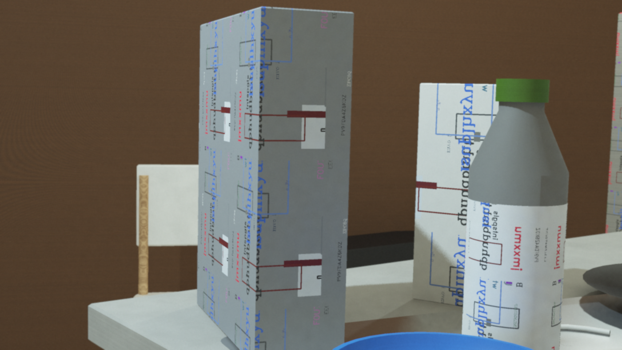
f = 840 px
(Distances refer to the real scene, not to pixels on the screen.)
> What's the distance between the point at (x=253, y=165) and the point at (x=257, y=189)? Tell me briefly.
Around 0.017 m.
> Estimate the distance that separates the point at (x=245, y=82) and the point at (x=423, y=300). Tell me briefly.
Roughly 0.26 m.
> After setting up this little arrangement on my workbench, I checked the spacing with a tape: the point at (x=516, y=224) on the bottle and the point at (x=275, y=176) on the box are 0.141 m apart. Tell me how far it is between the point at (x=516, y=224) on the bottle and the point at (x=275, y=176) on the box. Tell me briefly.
Straight line: 0.141 m.
